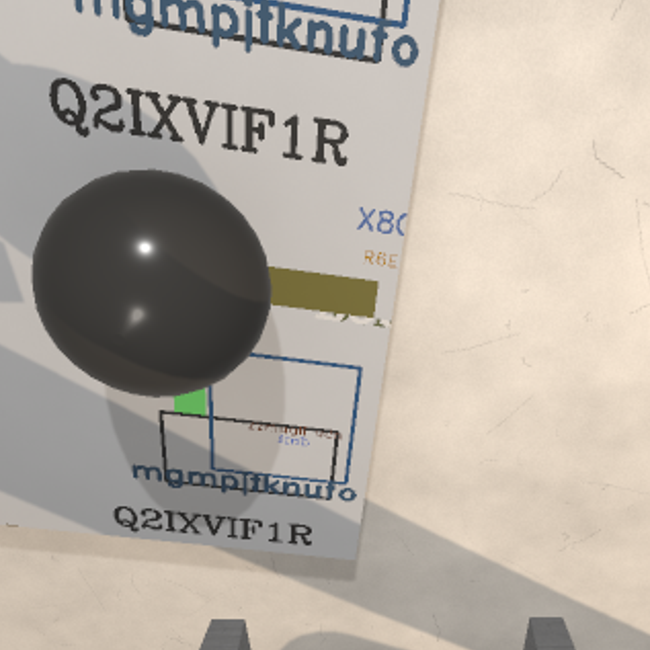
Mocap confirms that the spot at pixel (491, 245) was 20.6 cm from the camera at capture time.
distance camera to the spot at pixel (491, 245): 20.6 cm.
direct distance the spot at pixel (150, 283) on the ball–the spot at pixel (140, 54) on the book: 6.6 cm.
